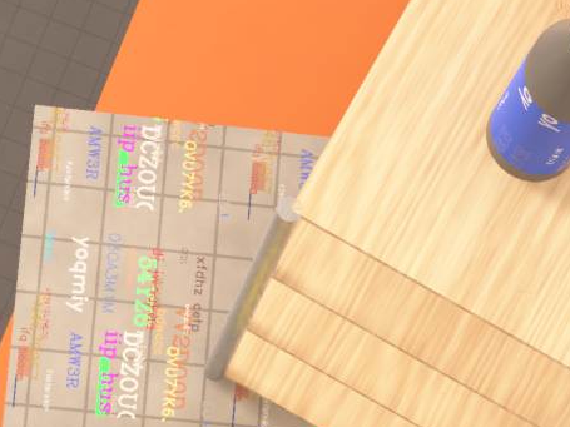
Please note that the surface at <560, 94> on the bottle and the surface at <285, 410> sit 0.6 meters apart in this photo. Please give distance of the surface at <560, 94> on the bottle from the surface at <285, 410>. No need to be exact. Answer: 0.6 meters.
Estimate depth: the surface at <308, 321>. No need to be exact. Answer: 2.2 meters.
